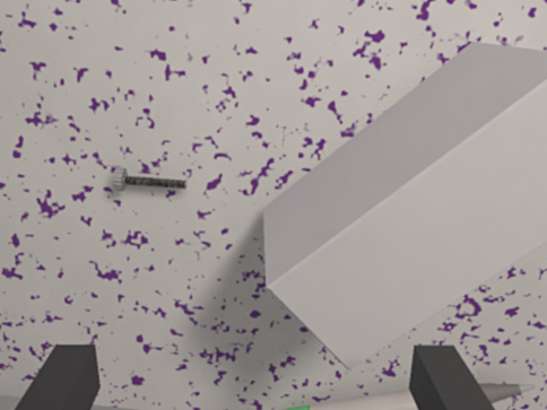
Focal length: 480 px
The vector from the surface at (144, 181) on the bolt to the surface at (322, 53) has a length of 4.2 inches.
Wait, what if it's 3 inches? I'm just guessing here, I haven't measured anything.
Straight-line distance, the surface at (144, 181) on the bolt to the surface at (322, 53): 4.2 inches.
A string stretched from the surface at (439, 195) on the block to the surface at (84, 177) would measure 6.8 inches.
